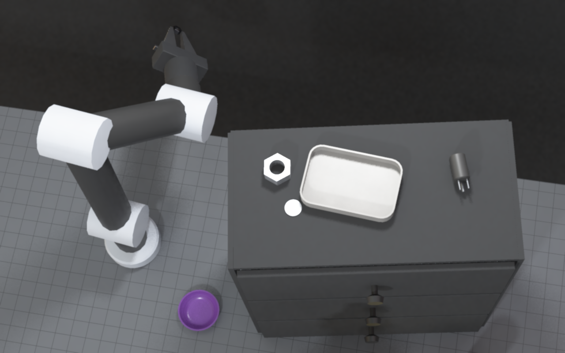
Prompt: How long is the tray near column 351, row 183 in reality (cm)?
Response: 14 centimetres.

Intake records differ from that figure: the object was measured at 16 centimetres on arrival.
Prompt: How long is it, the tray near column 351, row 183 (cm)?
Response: 16 centimetres.

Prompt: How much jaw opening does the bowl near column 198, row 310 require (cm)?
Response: 9 centimetres.

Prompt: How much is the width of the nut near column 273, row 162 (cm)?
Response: 4 centimetres.

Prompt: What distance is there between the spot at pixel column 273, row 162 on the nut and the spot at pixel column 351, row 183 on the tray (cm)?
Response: 13 centimetres.

